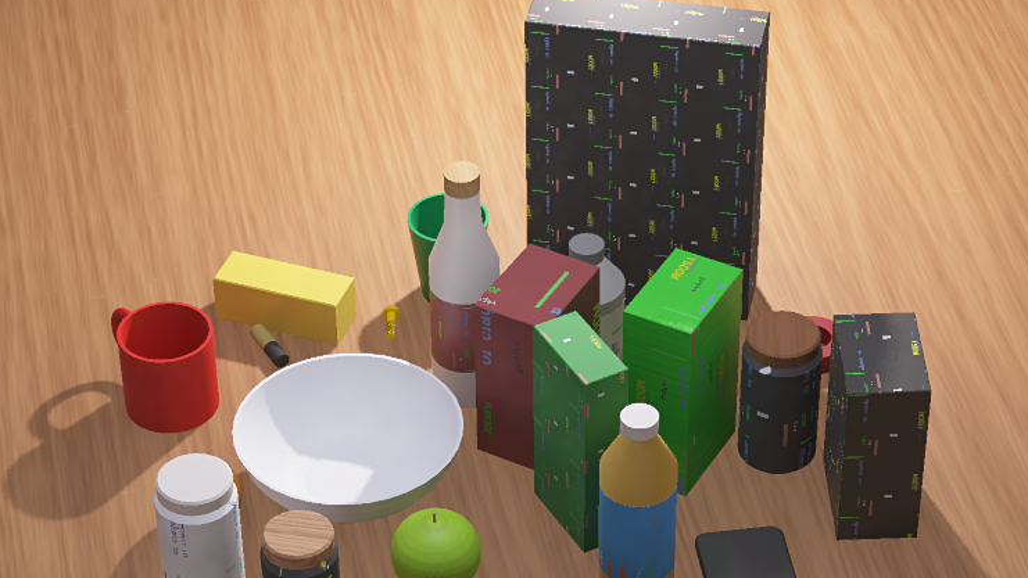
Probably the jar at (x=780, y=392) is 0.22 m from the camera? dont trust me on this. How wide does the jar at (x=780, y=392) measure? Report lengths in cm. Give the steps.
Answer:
Distance ≈ 261.7 cm
Edges: (741, 390), (819, 394)
Apparent size = √((819 - 741)² + (394 - 390)²) = 78 px
Focal length ≈ 3180 px
Actual size = distance · apparent size / focal length = 261.7 · 78 / 3180 = 6.4 cm
